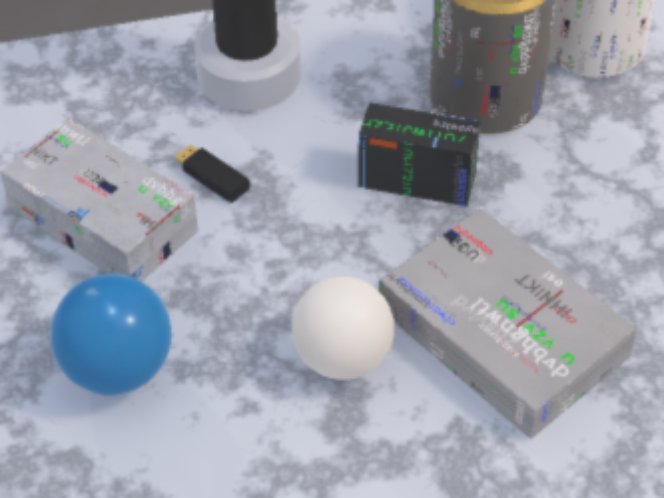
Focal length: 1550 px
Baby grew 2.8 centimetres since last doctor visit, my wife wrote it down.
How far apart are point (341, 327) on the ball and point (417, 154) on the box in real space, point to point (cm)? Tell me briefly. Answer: About 14.6 cm apart.
